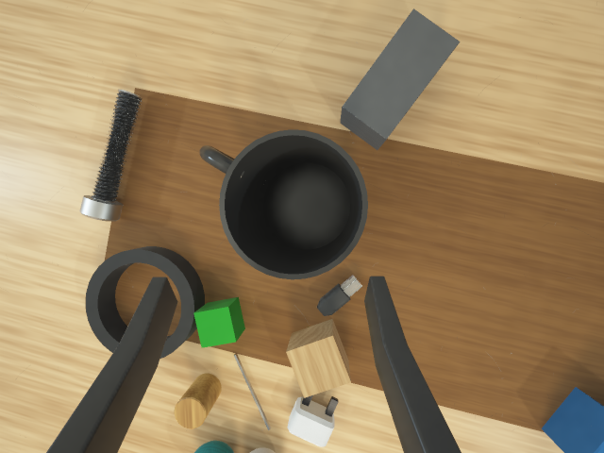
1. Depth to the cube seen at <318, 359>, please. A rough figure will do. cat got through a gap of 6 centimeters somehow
26 centimeters
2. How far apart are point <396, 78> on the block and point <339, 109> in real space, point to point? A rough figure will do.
6 centimeters
